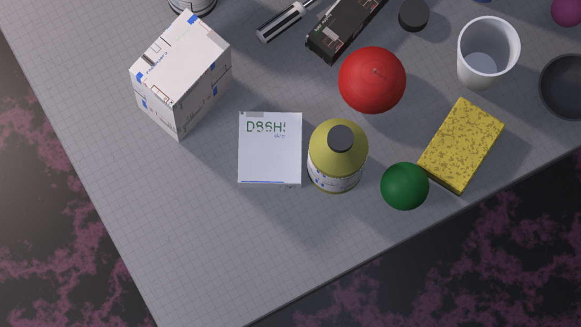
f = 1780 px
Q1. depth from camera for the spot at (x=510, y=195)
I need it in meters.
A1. 2.96m

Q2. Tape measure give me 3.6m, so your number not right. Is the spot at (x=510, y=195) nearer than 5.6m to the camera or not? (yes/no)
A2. yes

